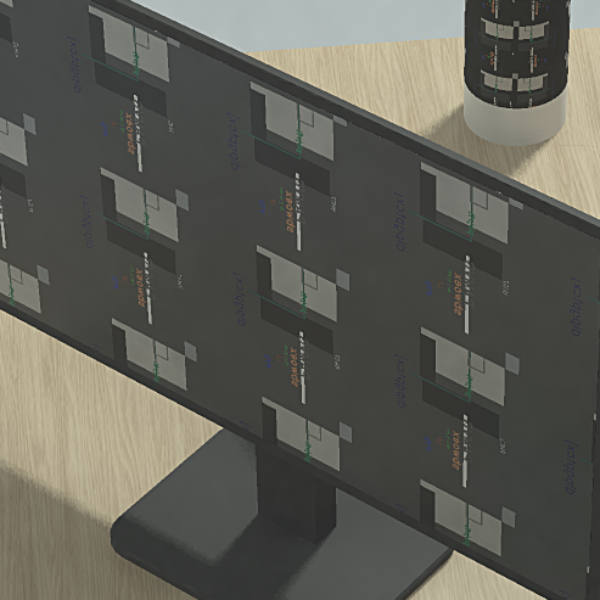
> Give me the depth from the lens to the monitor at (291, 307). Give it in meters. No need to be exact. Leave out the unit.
2.5
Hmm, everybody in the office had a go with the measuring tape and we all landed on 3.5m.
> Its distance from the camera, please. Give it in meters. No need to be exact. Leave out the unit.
3.5
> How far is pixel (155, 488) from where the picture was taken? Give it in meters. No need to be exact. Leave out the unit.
3.8
